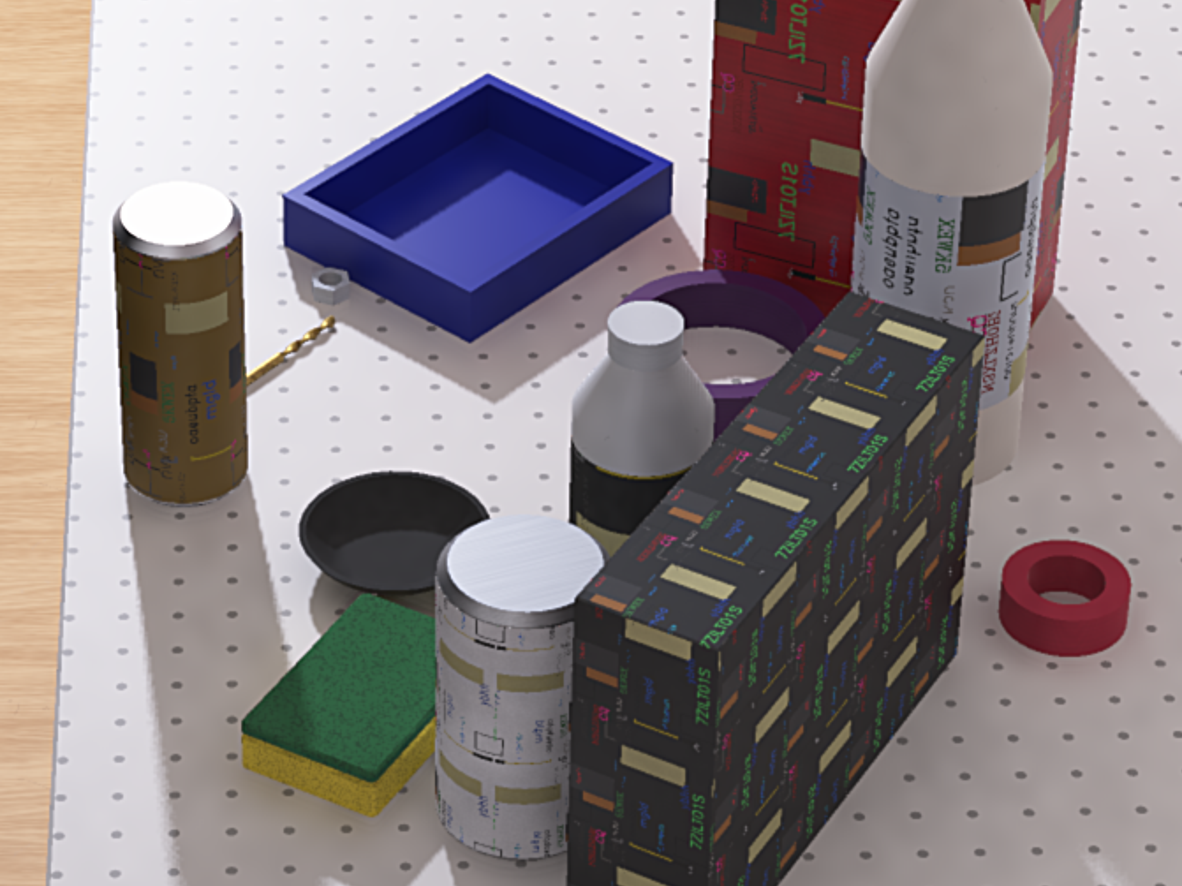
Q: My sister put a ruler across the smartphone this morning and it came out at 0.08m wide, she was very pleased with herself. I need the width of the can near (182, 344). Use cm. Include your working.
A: Distance ~ 186.5 cm
Endpoints: (118, 346), (243, 343)
Size in the image = sqrt((243 - 118)**2 + (346 - 343)**2) = 125 px
Focal length ~ 4530 px
Physical size = distance * size in the image / focal length = 186.5 * 125 / 4530 = 5.1 cm
